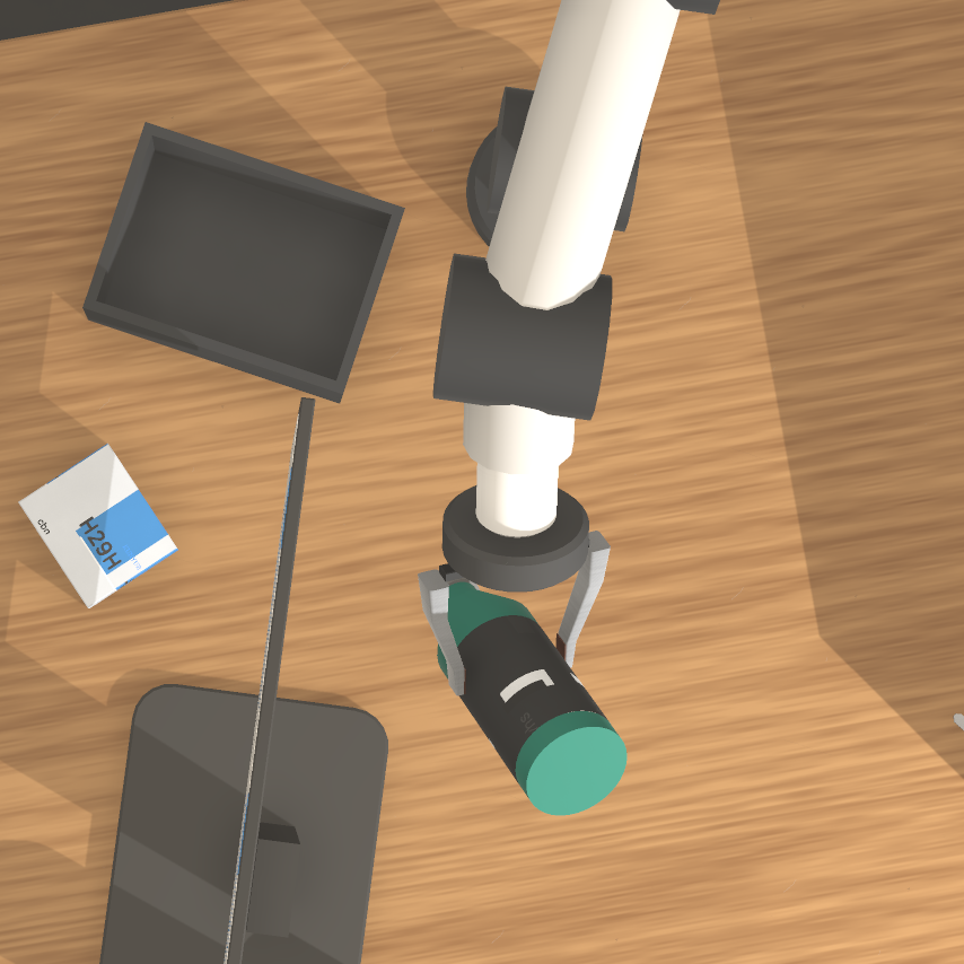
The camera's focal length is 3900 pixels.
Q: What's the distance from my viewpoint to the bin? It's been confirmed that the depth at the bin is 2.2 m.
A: That's 2.2 m.
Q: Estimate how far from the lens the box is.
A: 2.17 m.
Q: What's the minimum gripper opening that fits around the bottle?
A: 0.05 m wide.
